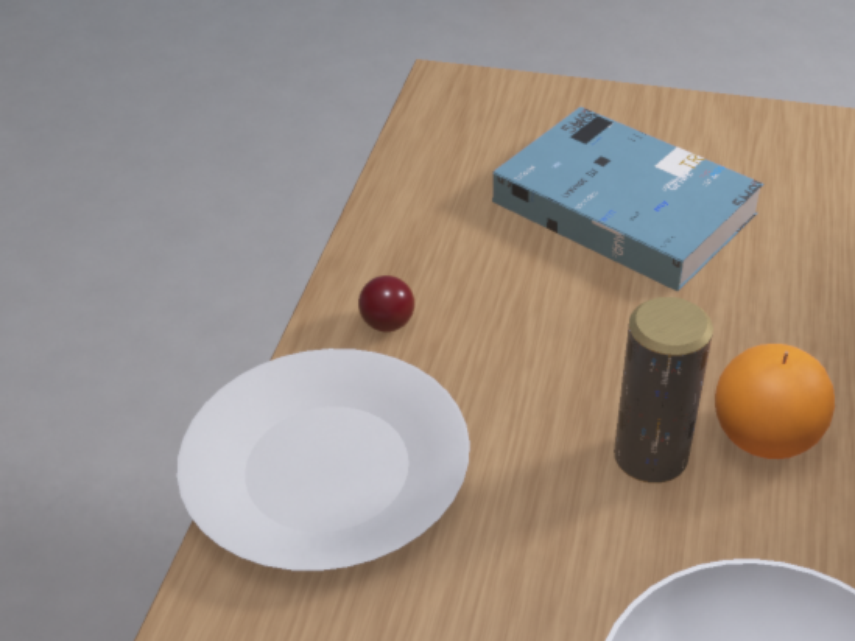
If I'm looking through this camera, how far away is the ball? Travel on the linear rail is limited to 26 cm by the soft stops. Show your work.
Real size ≈ 4.2 cm
Opposite edges: (358, 303), (413, 303)
Size in pixels = 413 − 358 = 55 px
Focal length ≈ 1160 px
Distance = focal length × real size / size in pixels = 1160 × 4.2 / 55 = 88.6 cm
